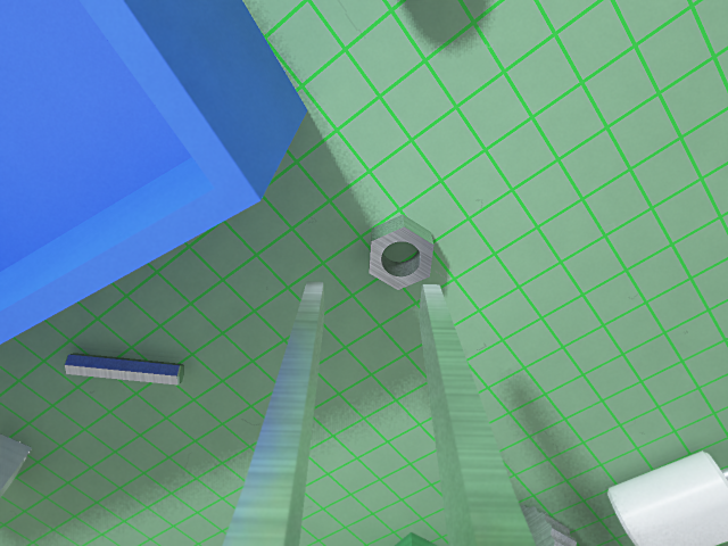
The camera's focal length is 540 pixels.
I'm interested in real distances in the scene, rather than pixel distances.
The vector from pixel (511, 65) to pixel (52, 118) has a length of 13.2 centimeters.
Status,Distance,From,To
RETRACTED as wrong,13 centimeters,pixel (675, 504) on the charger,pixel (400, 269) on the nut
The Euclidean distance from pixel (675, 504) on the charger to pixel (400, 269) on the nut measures 14.3 centimeters.
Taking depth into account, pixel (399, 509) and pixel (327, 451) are 4.7 centimeters apart.
